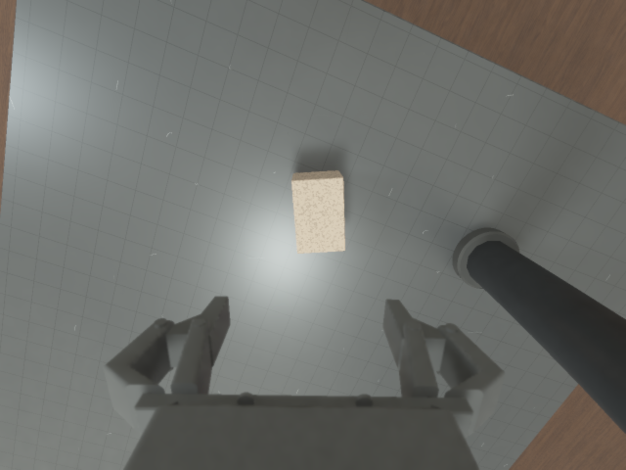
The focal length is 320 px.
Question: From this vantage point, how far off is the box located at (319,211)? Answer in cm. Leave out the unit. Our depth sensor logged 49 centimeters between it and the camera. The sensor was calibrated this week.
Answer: 49

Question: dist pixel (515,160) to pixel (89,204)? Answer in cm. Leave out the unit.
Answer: 74.3

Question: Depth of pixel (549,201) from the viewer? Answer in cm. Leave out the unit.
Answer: 57.4

